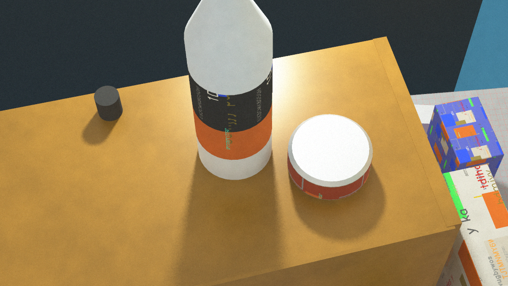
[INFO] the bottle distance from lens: 0.721 m.
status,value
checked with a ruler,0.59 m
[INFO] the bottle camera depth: 0.59 m.
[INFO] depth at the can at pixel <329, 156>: 0.698 m.
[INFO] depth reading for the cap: 0.725 m.
